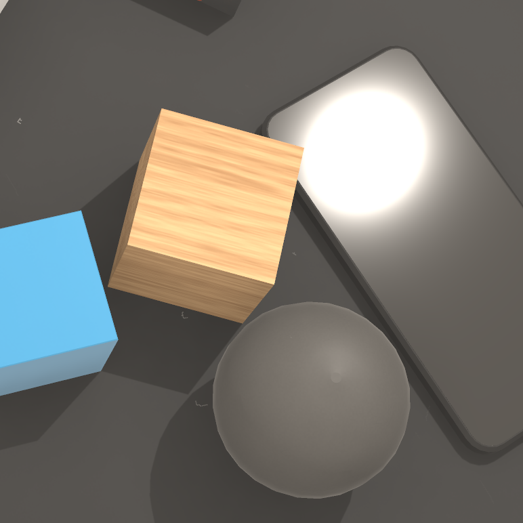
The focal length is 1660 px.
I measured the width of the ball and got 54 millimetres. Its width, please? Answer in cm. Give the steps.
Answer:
True span = 5.4 cm (as stated)
So the width is 5.4 cm.
